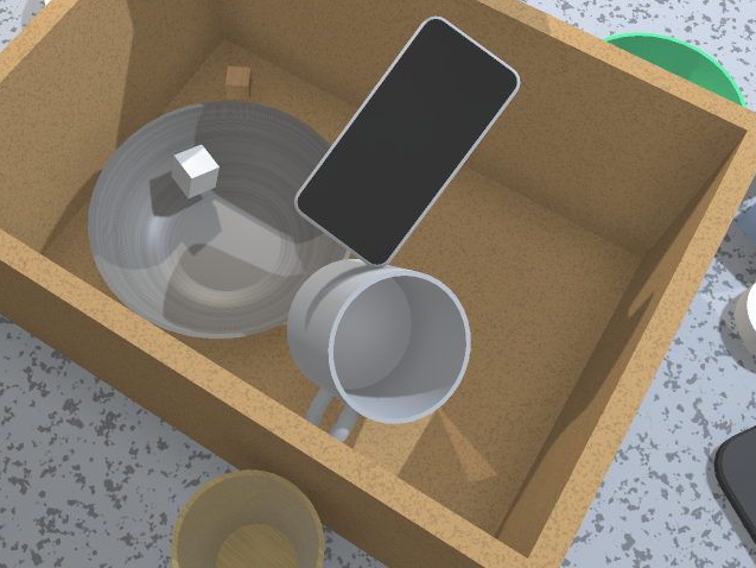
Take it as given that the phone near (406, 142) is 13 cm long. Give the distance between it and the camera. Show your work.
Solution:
Physical size = 13.0 cm (your figure)
Edge pixels: (334, 239), (479, 44)
Apparent size = sqrt((479 - 334)^2 + (239 - 44)^2) = 243 px
Focal length: about 880 px
Depth = focal length * physical size / apparent size = 880 * 13.0 / 243 = 47.1 cm
